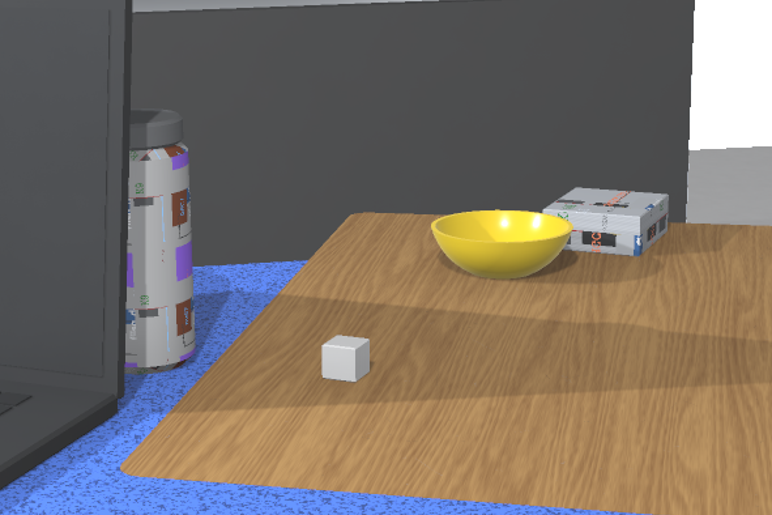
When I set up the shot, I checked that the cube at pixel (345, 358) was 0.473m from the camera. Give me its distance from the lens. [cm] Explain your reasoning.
Depth = 47.3 cm (your figure)
So the depth is 47.3 cm.
